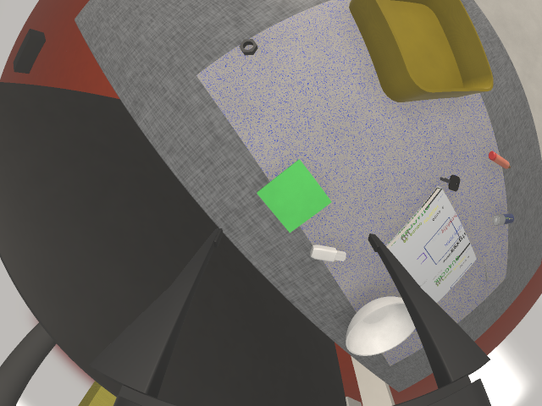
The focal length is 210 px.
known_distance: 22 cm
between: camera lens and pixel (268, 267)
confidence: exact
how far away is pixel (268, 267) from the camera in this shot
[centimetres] 22
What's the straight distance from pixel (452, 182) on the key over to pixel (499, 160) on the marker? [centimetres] 9.8
